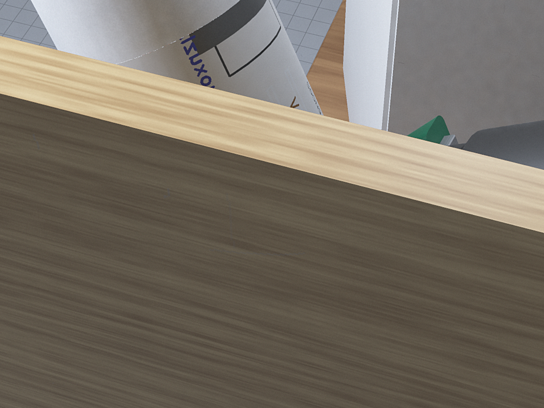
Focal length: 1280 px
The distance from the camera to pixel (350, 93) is 0.987 m.
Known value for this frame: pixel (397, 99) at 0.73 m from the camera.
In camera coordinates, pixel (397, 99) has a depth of 0.73 m.
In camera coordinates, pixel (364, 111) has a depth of 0.849 m.
